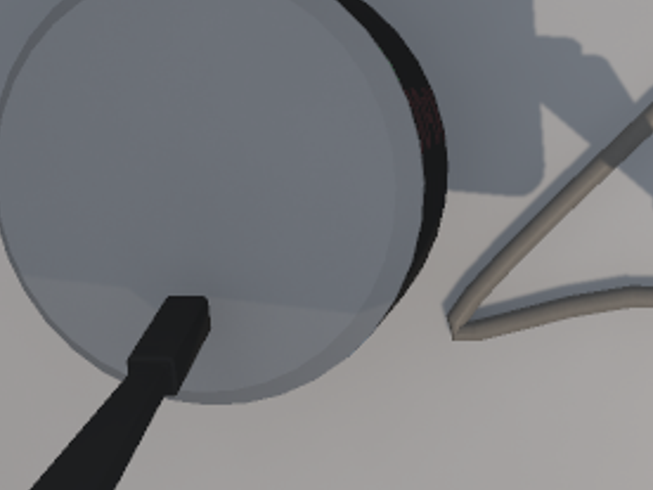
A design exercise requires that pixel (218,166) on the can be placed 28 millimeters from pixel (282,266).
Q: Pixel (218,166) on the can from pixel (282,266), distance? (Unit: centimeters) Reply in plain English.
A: Pixel (218,166) on the can and pixel (282,266) are 2.1 cm apart.
